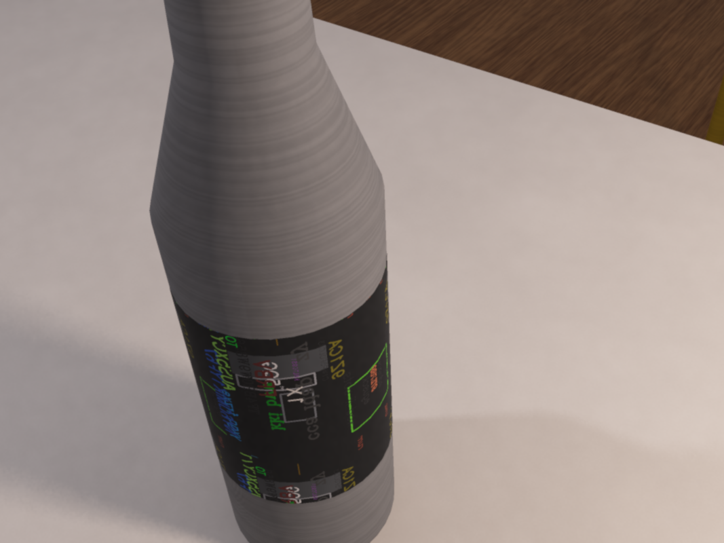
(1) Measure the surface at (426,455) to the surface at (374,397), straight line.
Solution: Roughly 3.2 inches.
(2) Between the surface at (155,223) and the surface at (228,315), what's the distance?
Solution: Roughly 1.1 inches.
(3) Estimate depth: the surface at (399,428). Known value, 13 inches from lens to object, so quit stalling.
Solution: 13 inches.
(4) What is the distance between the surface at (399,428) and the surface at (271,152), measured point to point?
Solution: Roughly 7 inches.
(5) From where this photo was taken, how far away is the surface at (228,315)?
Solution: Roughly 8 inches.
